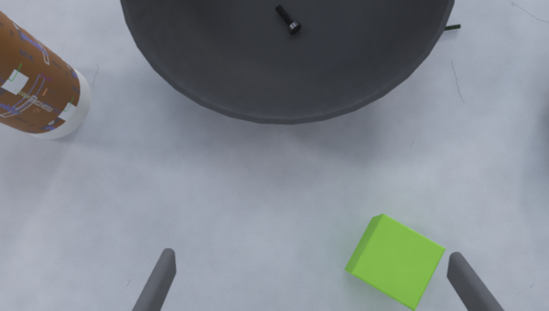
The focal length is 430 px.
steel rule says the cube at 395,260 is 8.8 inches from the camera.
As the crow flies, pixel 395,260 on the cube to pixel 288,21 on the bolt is 6.5 inches.
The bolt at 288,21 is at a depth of 11.1 inches.
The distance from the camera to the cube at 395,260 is 8.8 inches.
